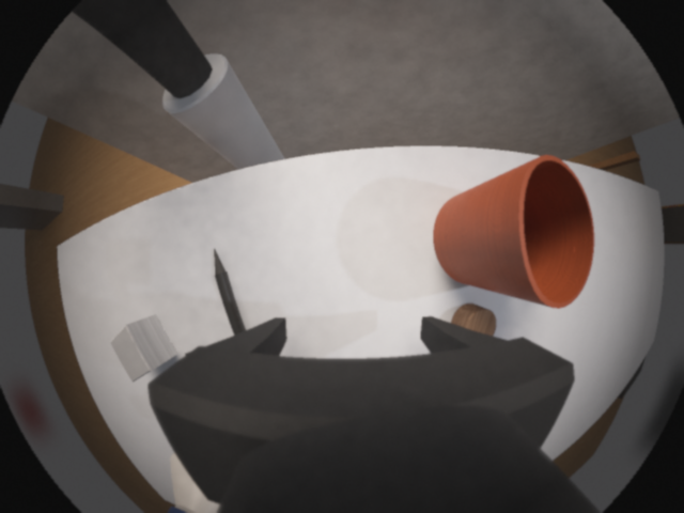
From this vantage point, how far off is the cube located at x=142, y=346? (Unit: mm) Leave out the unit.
143
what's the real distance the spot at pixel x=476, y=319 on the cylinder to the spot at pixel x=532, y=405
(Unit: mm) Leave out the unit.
150
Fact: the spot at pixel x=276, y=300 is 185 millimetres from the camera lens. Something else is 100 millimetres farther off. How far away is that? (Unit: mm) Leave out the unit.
285
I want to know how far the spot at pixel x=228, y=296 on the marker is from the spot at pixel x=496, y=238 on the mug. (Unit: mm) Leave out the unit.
196
